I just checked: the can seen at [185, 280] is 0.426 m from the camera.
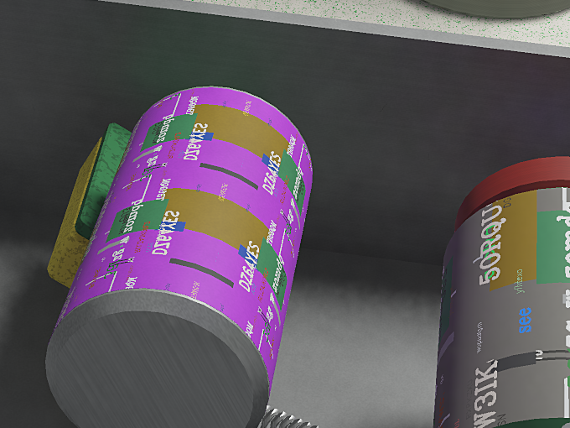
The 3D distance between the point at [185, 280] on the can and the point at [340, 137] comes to 0.198 m.
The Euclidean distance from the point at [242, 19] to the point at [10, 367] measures 0.164 m.
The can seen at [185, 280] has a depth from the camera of 0.426 m.
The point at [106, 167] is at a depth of 0.56 m.
